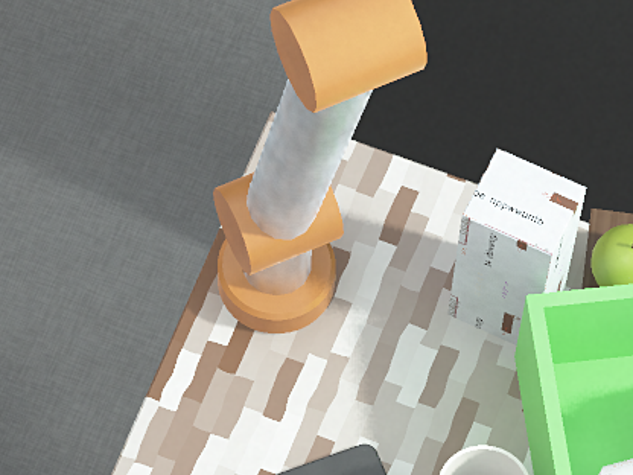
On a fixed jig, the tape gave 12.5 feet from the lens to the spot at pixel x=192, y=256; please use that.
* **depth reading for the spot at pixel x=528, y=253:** 8.6 feet.
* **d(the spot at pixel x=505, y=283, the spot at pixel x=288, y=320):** 0.6 feet.
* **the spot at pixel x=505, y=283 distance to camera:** 8.8 feet.
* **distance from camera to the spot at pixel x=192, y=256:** 12.5 feet.
